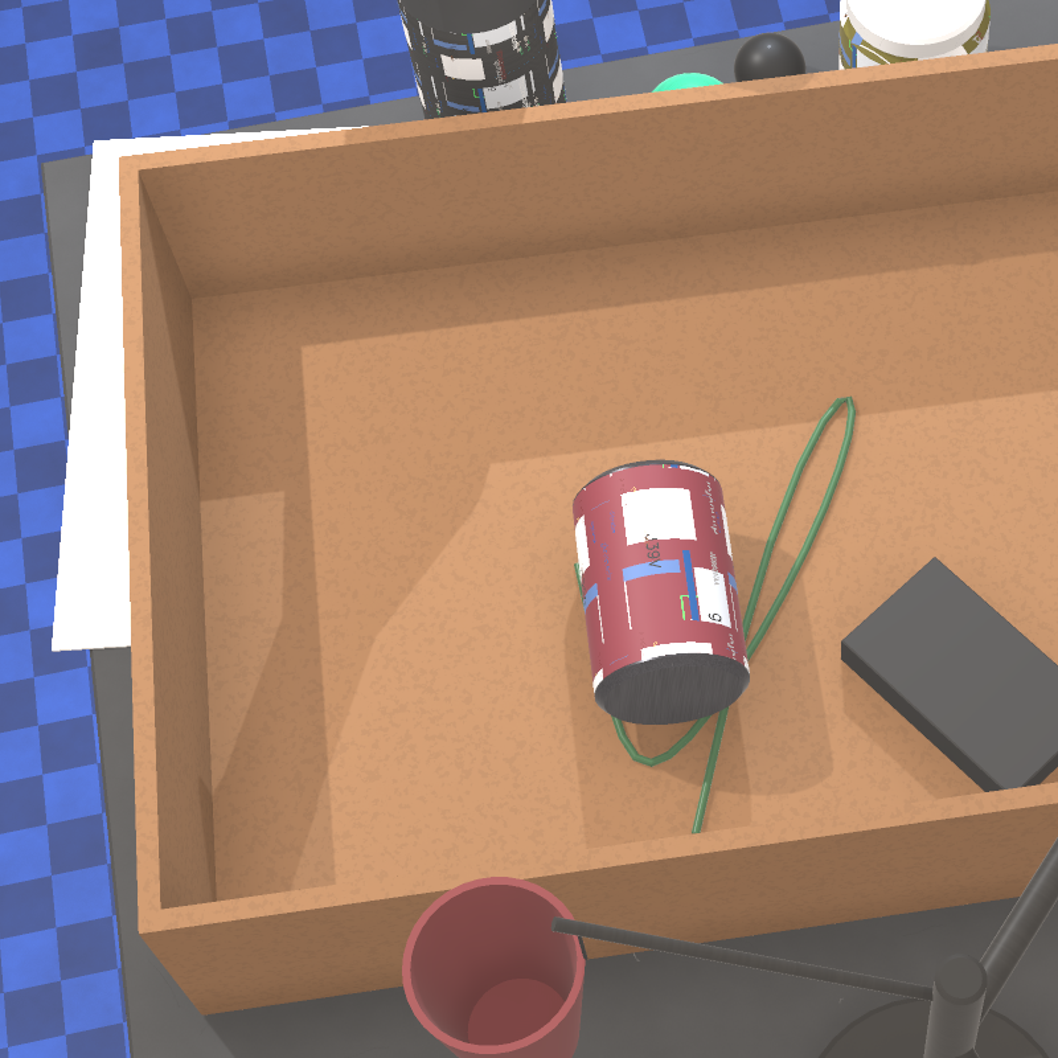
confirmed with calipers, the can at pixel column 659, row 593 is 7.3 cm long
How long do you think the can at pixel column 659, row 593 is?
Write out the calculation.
Actual span = 7.3 cm (as stated)
No estimate is needed, so the answer is 7.3 cm.
